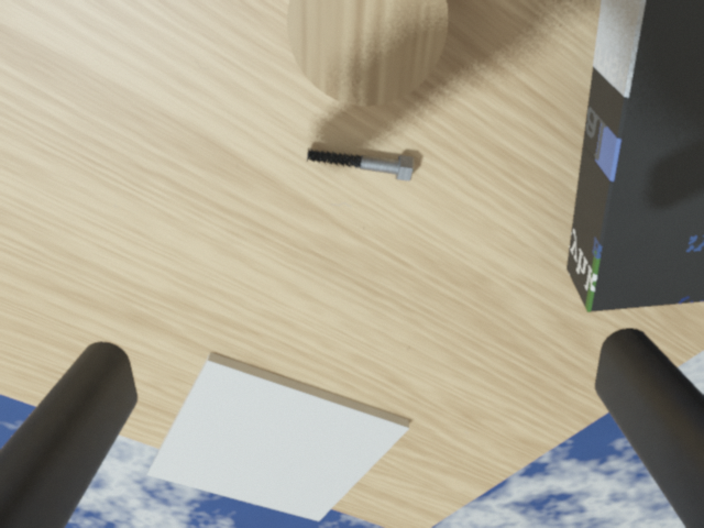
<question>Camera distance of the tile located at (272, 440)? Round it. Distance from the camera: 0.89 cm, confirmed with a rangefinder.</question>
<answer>Roughly 27 cm. The 0.89 cm figure must have the wrong number or unit.</answer>
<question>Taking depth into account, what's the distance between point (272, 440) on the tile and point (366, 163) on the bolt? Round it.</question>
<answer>16 cm</answer>
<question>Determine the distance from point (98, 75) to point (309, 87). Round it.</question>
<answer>6 cm</answer>
